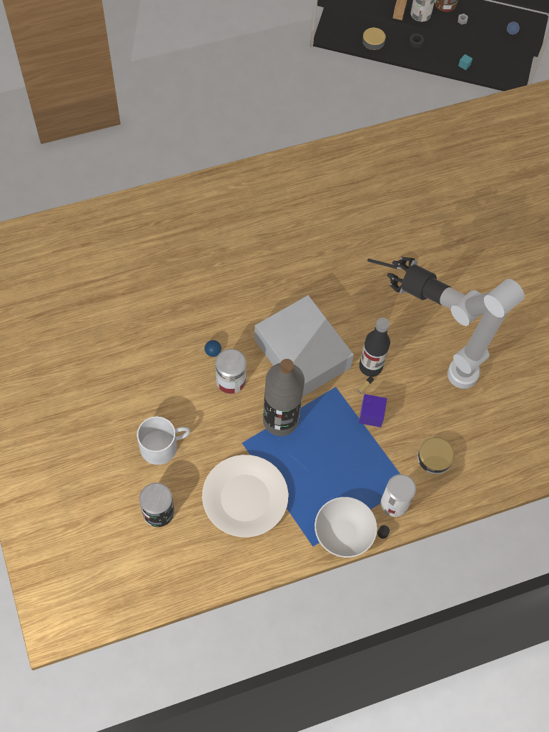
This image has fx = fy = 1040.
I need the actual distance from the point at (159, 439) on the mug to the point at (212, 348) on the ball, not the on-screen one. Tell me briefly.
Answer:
Roughly 0.27m.
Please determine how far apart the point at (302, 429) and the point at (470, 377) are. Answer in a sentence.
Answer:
I get 0.44m.
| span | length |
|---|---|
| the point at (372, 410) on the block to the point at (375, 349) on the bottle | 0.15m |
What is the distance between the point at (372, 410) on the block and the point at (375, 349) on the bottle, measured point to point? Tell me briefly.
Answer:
0.15m
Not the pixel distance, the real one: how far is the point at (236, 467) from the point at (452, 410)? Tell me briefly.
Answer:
Straight line: 0.55m.
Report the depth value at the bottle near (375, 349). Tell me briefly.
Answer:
2.46m.
